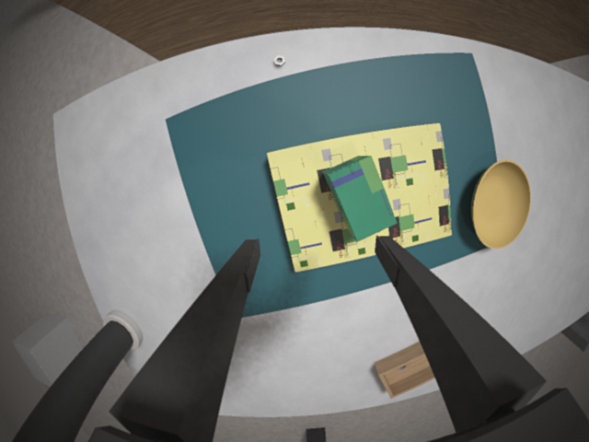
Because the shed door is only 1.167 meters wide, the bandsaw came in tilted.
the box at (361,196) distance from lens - 0.247 meters
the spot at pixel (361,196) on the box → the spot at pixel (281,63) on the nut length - 0.201 meters
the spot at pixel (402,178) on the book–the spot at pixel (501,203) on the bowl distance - 0.214 meters
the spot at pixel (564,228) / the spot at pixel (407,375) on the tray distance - 0.487 meters
